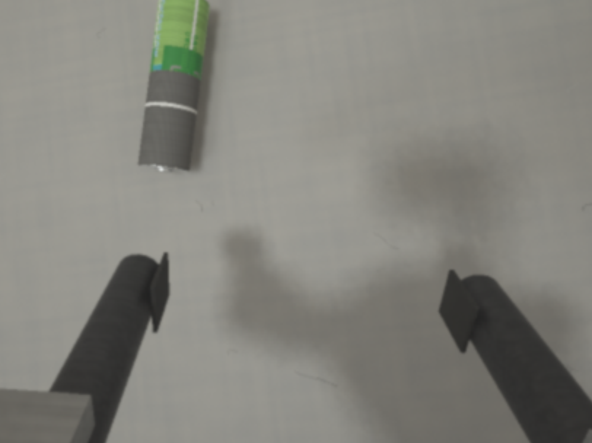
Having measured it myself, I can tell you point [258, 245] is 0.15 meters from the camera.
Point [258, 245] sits 0.15 meters from the camera.
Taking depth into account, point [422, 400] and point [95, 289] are 0.113 meters apart.
